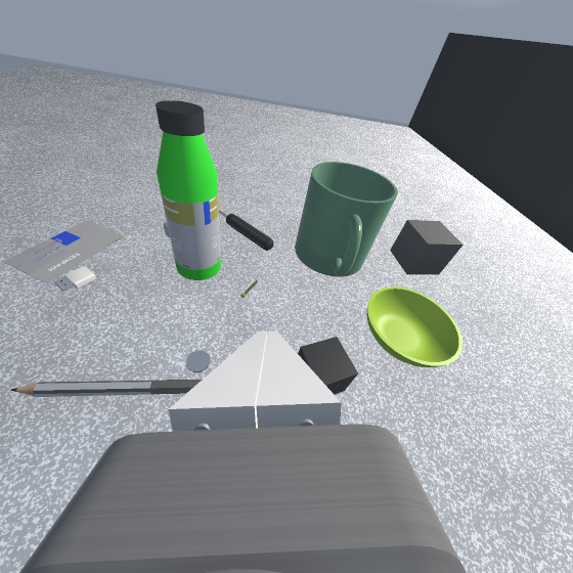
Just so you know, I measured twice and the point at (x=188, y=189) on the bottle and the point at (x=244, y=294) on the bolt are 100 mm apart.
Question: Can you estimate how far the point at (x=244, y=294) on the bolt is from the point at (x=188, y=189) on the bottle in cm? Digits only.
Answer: 10

